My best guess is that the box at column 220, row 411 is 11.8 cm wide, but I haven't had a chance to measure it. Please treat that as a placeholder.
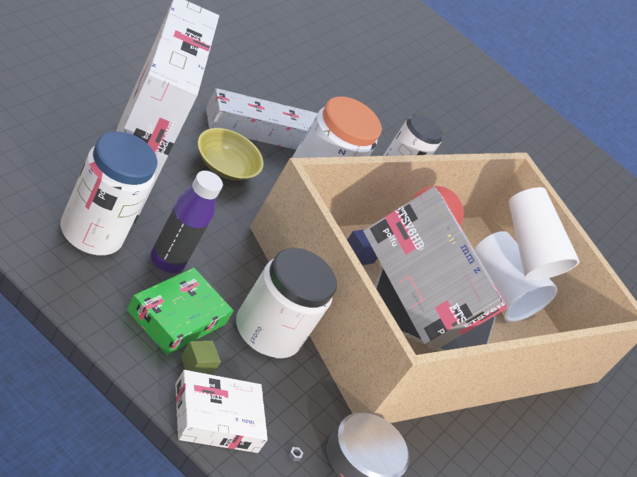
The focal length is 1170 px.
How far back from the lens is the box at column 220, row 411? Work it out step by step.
True size ≈ 9.3 cm
Opposite edges: (177, 404), (265, 418)
Size in the image = sqrt((265 - 177)^2 + (418 - 404)^2) = 89 px
Depth = focal length * true size / size in the image = 1170 * 9.3 / 89 = 122.3 cm
